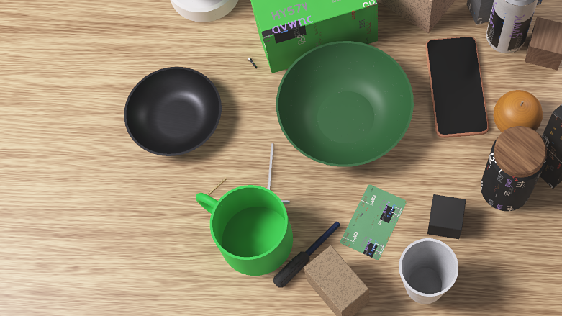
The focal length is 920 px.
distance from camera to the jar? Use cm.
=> 103.3
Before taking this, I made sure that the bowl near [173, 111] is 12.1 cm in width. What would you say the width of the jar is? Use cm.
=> 5.7
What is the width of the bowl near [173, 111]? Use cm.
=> 12.1
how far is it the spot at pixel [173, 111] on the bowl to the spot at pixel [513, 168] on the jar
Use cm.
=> 44.6
